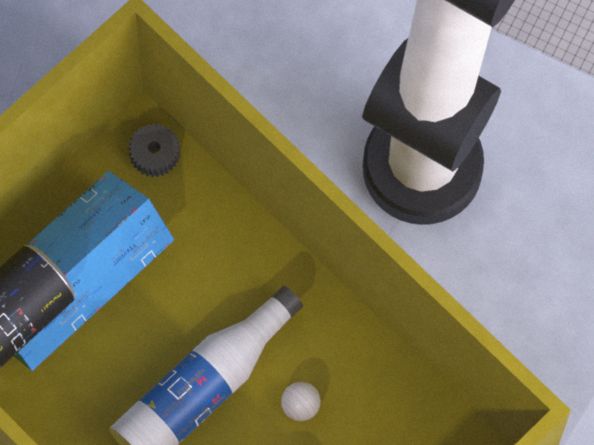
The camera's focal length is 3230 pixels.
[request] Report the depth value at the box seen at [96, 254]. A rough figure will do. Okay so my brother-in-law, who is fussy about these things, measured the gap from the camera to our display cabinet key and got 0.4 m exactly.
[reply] 3.3 m
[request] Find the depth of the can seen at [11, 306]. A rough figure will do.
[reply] 3.2 m
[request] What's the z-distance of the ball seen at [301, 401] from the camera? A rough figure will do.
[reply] 3.3 m
